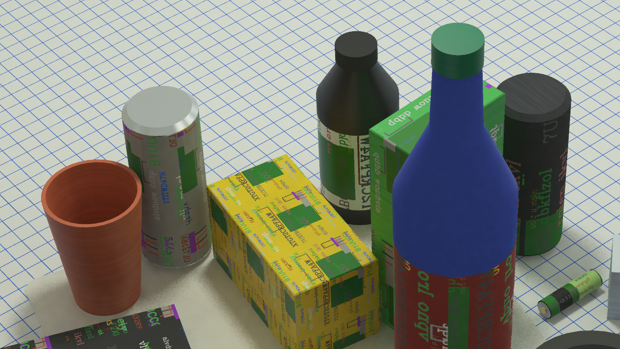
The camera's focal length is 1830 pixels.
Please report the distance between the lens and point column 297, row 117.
Depth: 1.45 m.

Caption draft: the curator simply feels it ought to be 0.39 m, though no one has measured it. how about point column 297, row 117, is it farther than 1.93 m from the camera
No.

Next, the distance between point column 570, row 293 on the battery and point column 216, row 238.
My estimate is 0.25 m.

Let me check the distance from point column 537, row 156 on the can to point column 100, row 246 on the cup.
Looks like 0.3 m.

